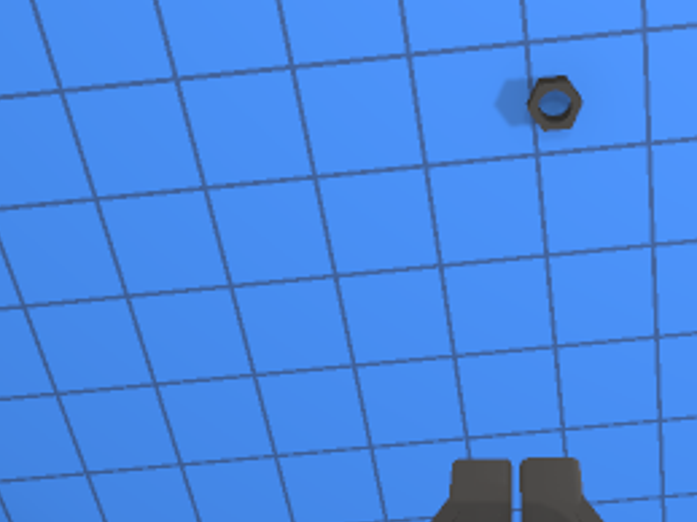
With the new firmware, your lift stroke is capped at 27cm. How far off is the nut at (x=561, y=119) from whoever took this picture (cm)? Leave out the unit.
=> 31
